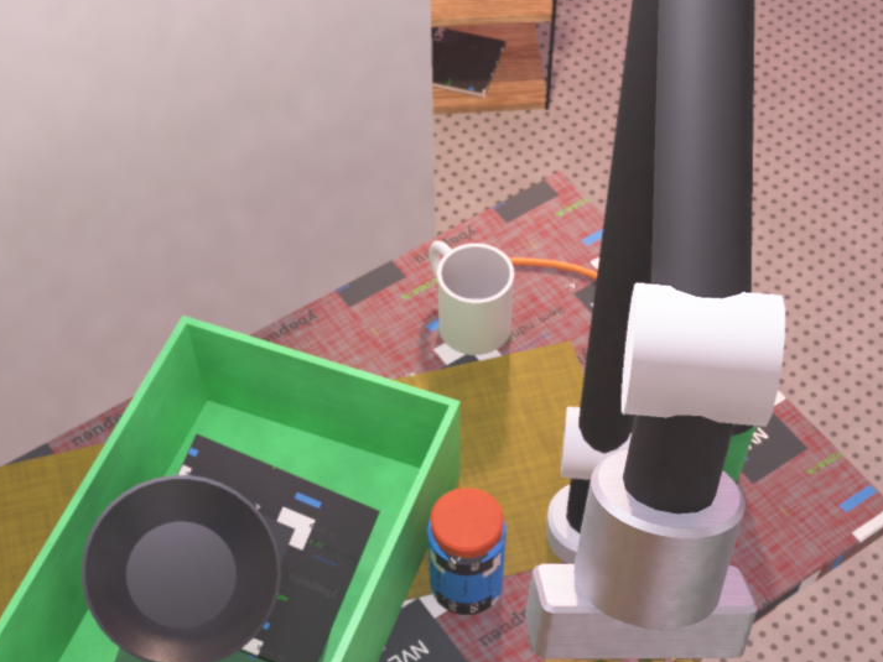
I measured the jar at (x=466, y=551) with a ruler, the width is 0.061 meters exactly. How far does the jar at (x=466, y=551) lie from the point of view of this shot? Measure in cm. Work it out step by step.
Actual size = 6.1 cm, as given
Edges: (429, 551), (504, 551)
Size in the image = 504 - 429 = 75 px
Focal length ~ 1380 px
Distance = focal length * actual size / size in the image = 1380 * 6.1 / 75 = 112.2 cm
